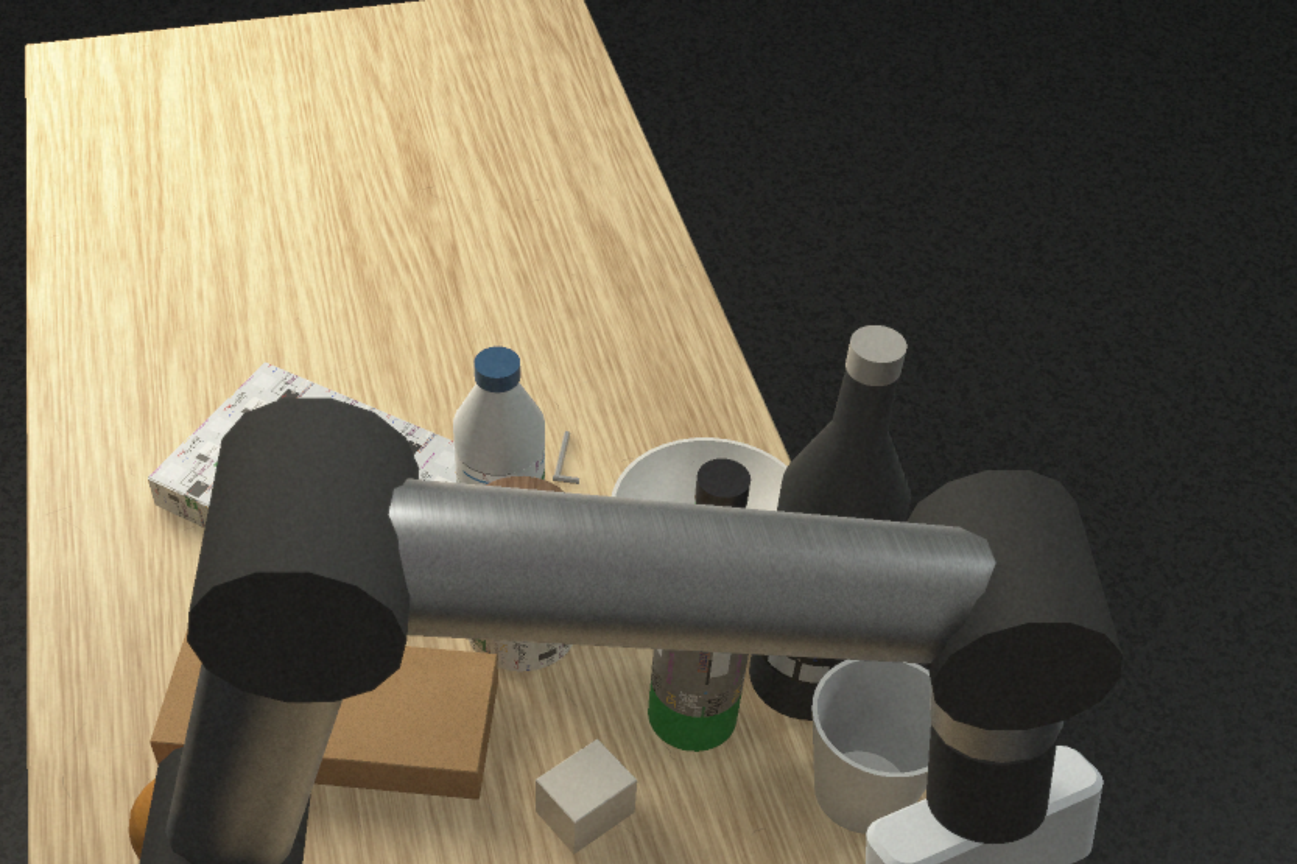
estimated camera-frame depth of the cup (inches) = 39.1
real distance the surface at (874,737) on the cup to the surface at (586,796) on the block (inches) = 7.8
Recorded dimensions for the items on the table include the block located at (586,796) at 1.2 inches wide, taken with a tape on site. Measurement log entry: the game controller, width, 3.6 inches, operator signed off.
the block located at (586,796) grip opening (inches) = 1.2
